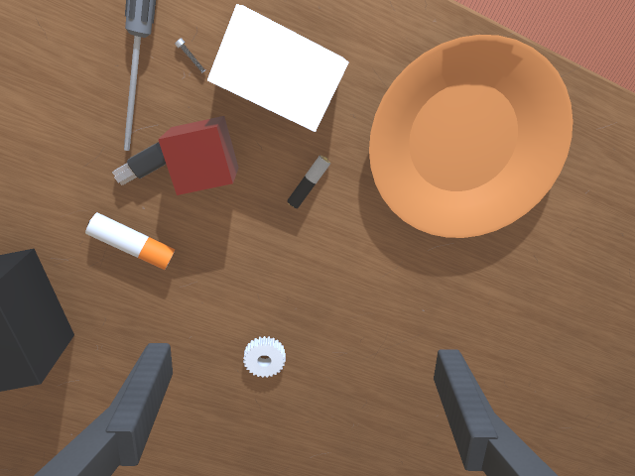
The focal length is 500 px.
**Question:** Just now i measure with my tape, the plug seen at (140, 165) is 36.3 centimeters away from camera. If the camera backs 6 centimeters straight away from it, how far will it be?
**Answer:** 42.3 centimeters

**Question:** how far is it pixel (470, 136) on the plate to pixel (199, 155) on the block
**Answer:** 19.9 centimeters

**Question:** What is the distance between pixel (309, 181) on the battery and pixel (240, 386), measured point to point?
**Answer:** 21 centimeters

